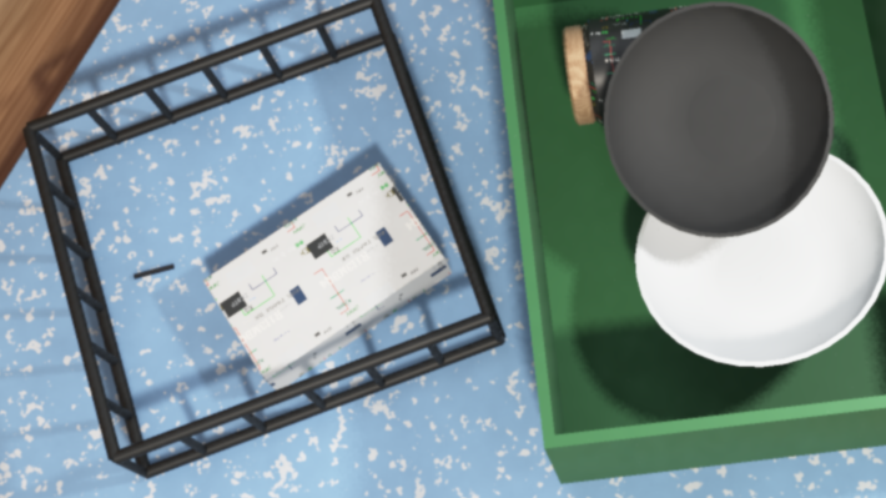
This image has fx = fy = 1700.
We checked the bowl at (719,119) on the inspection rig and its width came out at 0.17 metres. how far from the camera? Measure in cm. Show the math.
Physical span = 17.0 cm (given)
Edge pixels: (636, 37), (800, 201)
Span in the image = √((800 − 636)² + (201 − 37)²) = 232 px
Depth = focal length × physical span / span in the image = 1700 × 17.0 / 232 = 124.6 cm
